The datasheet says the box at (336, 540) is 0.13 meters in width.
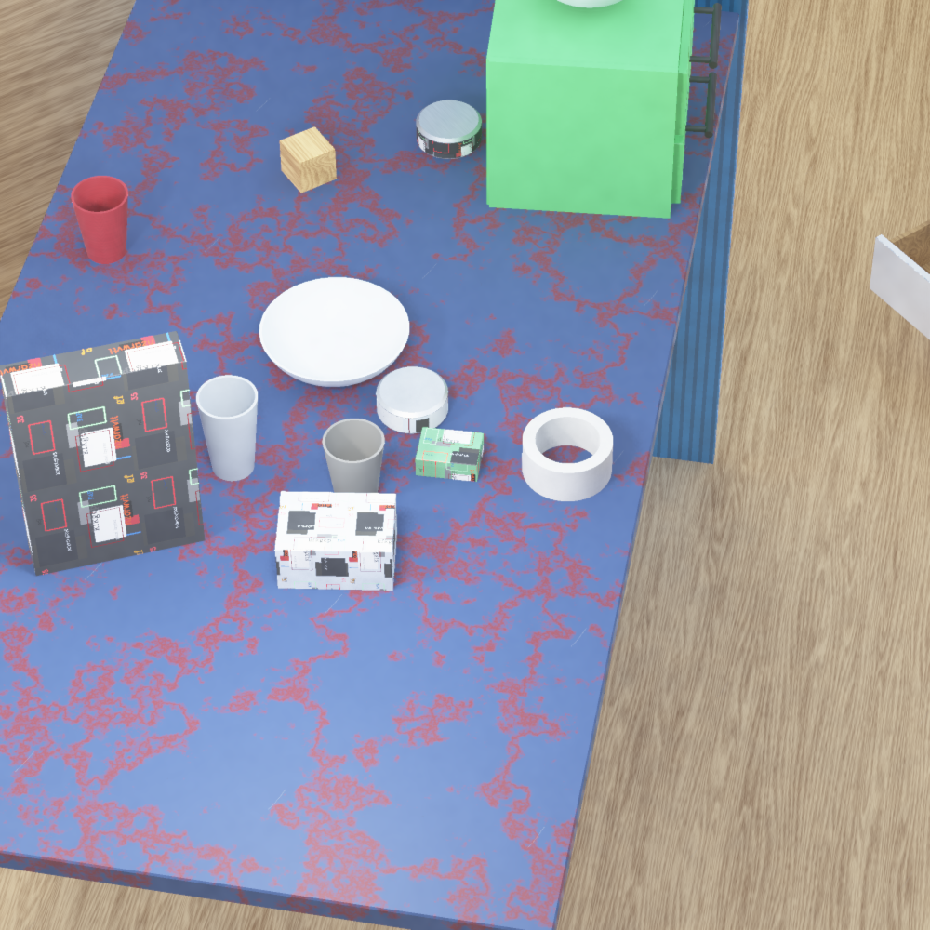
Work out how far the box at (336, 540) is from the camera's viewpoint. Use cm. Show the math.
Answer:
Actual span ≈ 13.0 cm (your figure)
Edge pixels: (276, 539), (395, 542)
Apparent span = √((395 - 276)² + (542 - 539)²) = 119 px
Focal length ≈ 3040 px
Depth = focal length × actual span / apparent span = 3040 × 13.0 / 119 = 332.1 cm
